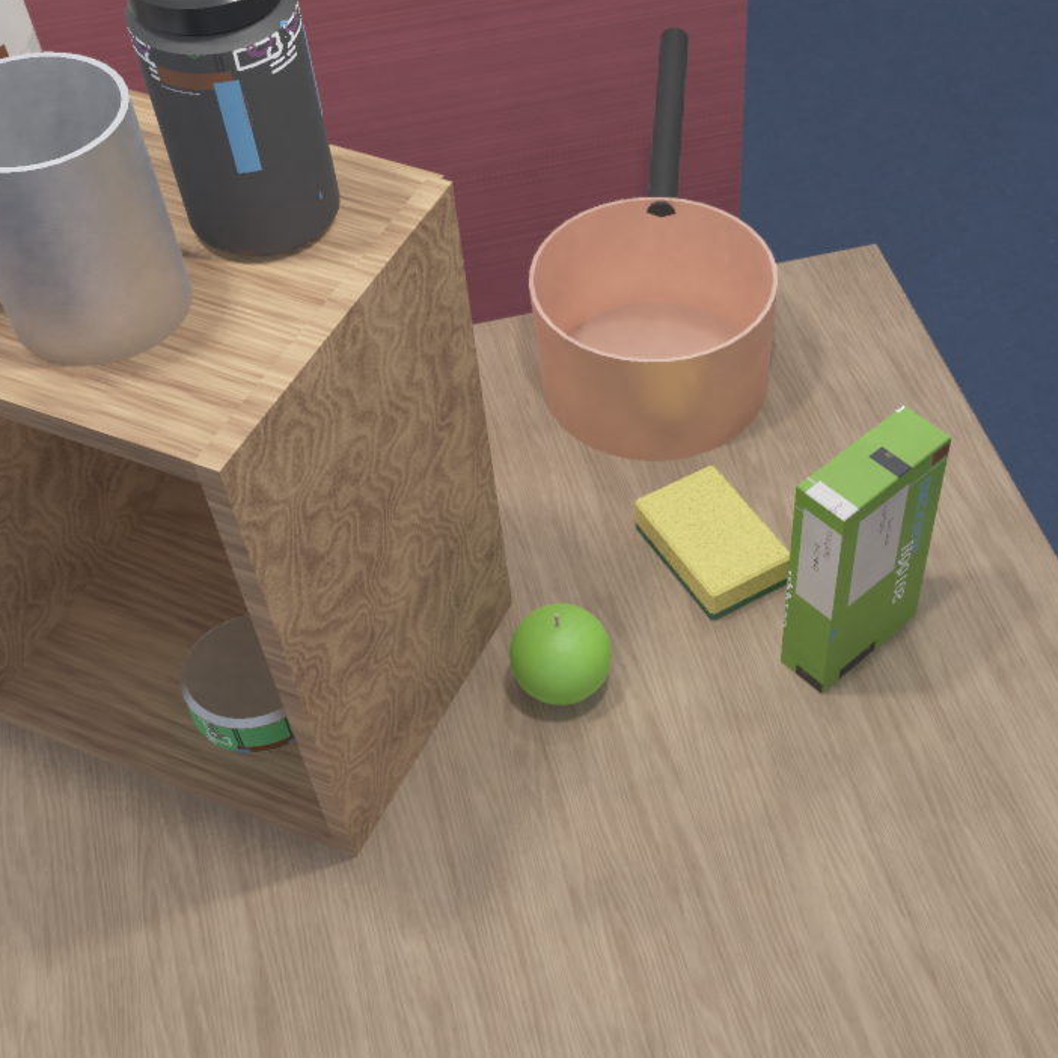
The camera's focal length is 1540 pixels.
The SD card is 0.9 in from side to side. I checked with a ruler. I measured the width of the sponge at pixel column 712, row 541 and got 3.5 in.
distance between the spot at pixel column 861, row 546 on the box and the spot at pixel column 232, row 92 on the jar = 20.8 in
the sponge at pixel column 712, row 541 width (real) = 3.5 in
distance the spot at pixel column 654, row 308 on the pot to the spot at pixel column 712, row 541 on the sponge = 13.2 in
